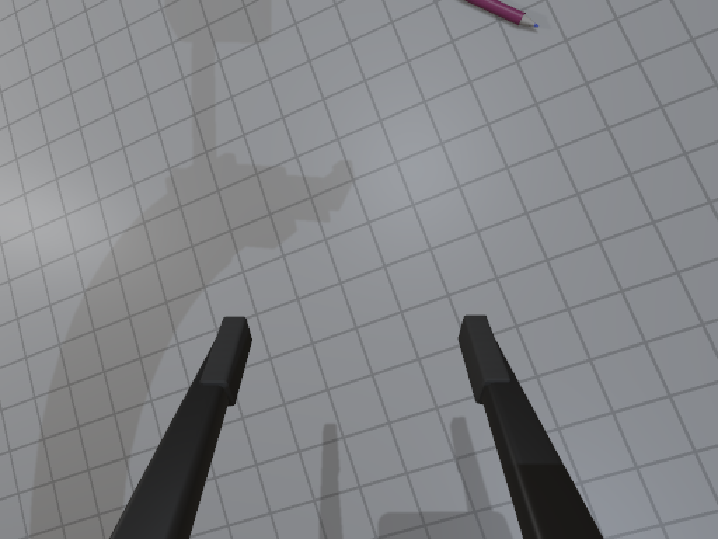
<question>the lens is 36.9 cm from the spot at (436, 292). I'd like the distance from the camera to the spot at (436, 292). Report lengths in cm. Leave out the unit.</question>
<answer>36.9</answer>
